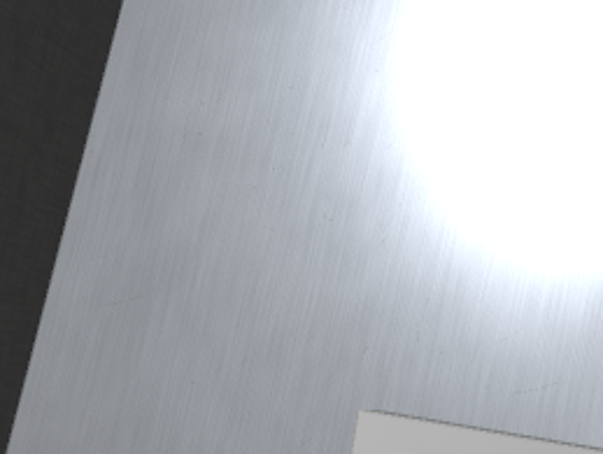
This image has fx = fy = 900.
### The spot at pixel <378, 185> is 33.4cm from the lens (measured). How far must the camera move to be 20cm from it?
13.4cm

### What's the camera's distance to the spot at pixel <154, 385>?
around 34.4cm

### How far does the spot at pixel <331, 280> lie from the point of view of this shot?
around 33.2cm

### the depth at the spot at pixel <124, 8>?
around 38cm

